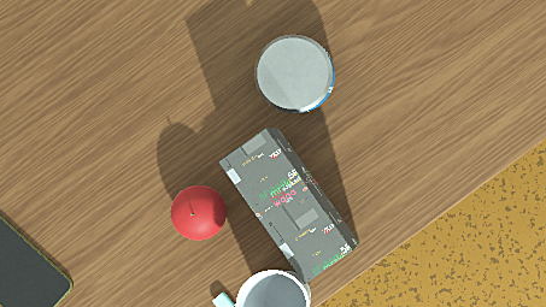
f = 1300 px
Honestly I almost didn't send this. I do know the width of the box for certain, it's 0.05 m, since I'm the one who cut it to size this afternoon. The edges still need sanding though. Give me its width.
0.05 m
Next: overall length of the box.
0.11 m
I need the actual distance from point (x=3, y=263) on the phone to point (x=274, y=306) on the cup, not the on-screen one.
0.22 m
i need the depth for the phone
1.05 m
